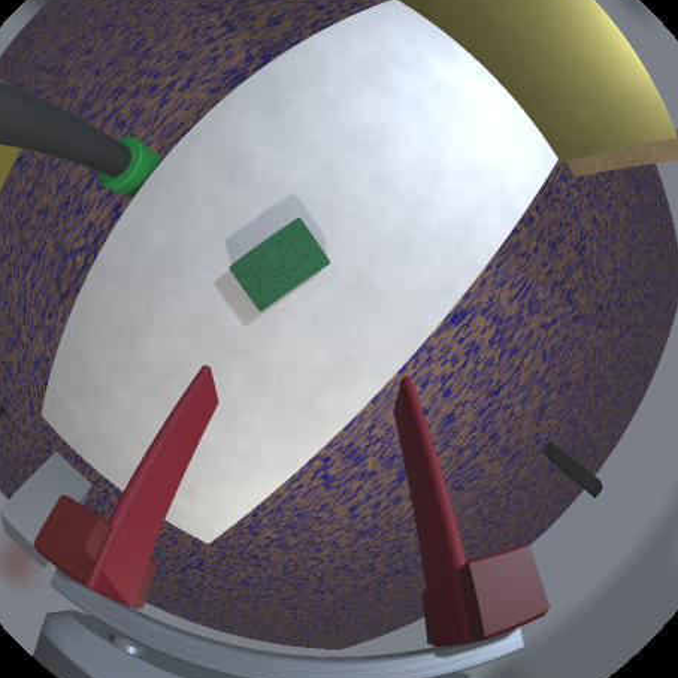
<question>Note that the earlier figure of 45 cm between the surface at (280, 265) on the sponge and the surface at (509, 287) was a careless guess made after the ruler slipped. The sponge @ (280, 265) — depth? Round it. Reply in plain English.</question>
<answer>Seen from the camera, the sponge @ (280, 265) lies at a depth of 35 cm.</answer>
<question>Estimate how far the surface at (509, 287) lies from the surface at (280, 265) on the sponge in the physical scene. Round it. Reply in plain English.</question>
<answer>The direct distance between the surface at (280, 265) on the sponge and the surface at (509, 287) works out to 149 cm.</answer>
